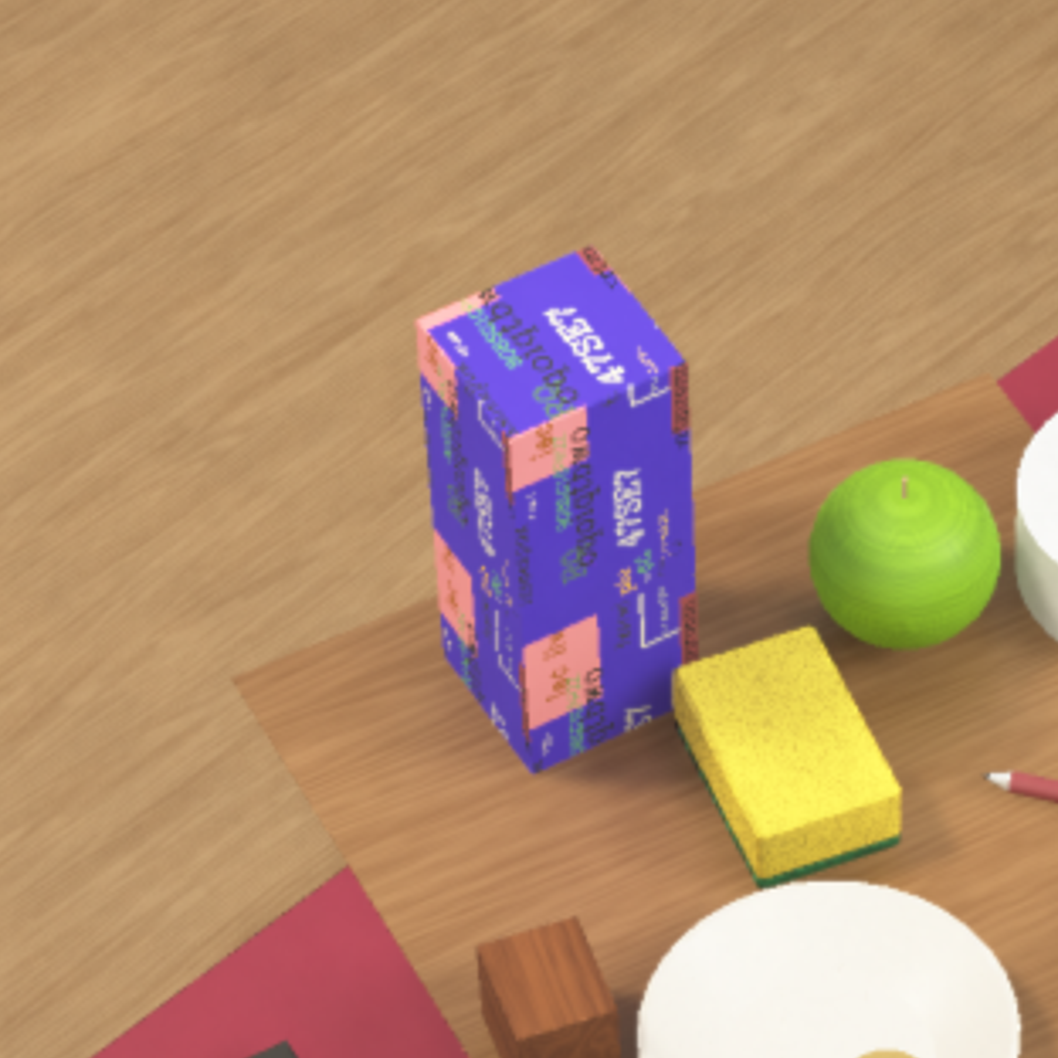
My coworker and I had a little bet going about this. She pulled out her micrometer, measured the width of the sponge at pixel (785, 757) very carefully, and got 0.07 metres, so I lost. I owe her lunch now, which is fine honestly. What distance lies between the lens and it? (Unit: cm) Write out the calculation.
Real size = 7.0 cm, as given
Edge pixels: (710, 795), (862, 719)
Size in pixels = √((862 - 710)² + (795 - 719)²) = 170 px
Focal length ≈ 6260 px
Depth = focal length × real size / size in pixels = 6260 × 7.0 / 170 = 257.8 cm
